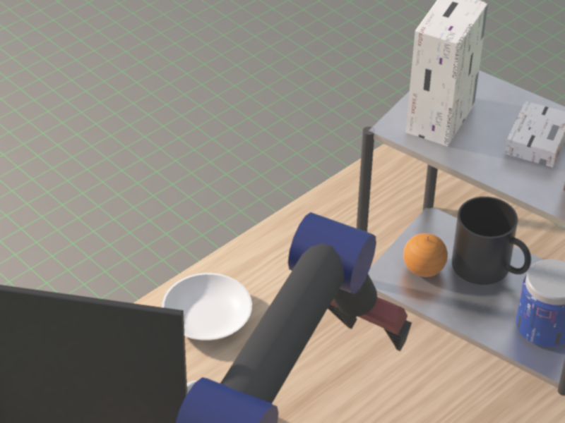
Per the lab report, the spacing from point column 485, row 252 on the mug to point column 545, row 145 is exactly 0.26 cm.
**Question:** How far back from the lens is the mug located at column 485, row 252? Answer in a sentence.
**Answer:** I'd say 2.15 meters.

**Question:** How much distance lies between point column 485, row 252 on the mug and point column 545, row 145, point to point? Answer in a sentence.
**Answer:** Roughly 0.26 meters. The 0.26 cm figure must have the wrong number or unit.

